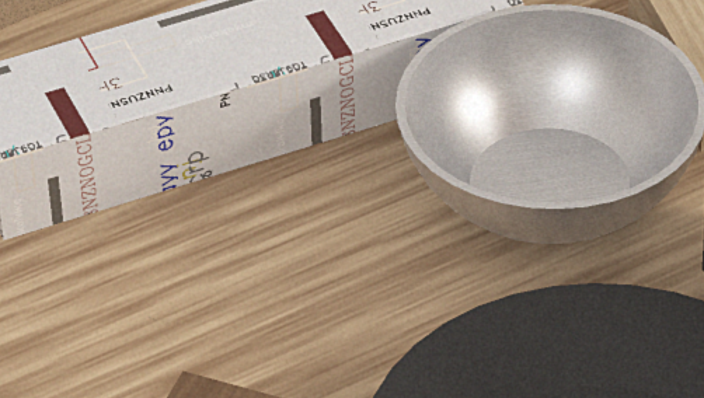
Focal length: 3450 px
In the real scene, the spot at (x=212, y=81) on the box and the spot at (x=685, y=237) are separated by 16 centimeters, point to point.
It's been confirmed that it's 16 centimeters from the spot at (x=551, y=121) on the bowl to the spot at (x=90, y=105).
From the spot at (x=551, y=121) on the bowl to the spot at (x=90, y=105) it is 16 centimeters.
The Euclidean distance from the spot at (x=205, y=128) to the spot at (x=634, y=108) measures 15 centimeters.
